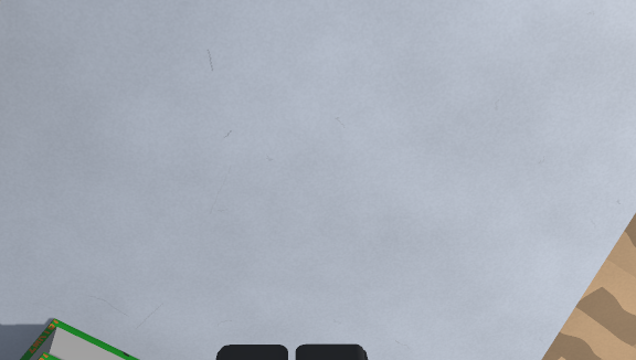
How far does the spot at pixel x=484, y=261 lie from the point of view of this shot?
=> approximately 8.5 inches
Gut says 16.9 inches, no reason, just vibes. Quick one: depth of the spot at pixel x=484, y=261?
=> approximately 8.5 inches
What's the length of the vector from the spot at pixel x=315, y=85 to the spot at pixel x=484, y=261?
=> approximately 3 inches
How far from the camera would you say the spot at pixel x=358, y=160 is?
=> approximately 7.6 inches
